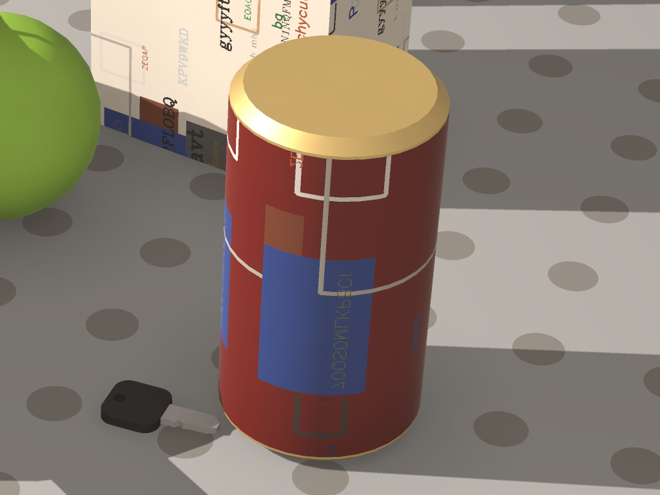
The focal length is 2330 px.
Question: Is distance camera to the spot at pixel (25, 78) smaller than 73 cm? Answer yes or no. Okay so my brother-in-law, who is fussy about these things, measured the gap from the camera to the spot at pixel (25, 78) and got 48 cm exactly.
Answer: yes

